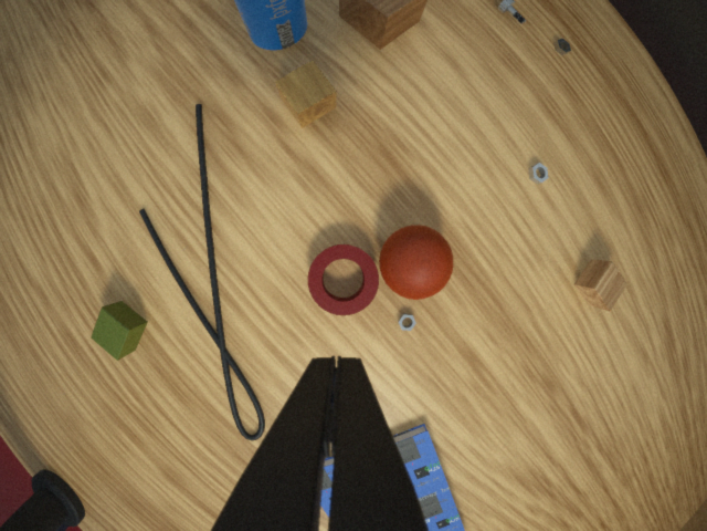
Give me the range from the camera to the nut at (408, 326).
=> 27.9cm
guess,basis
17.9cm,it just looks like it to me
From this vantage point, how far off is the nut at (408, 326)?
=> 27.9cm
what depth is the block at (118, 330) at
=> 23.9cm
